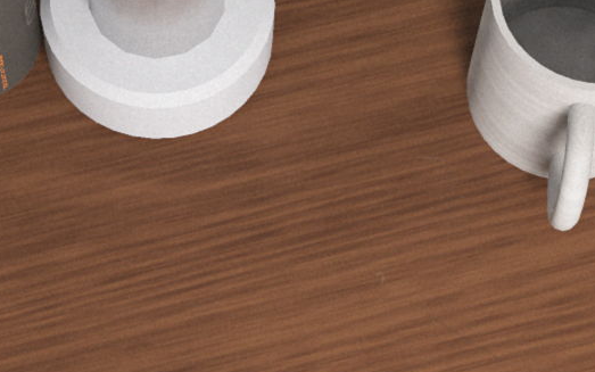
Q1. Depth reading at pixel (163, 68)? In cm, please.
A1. roughly 82 cm

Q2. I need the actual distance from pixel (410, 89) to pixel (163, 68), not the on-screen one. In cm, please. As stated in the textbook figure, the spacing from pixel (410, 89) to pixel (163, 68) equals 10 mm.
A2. It looks closer to 10 cm, so I'd double-check that 10 mm.

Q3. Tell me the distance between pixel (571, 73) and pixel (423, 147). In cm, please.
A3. roughly 7 cm

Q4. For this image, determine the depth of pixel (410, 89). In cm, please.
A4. roughly 86 cm

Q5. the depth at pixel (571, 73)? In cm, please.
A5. roughly 86 cm

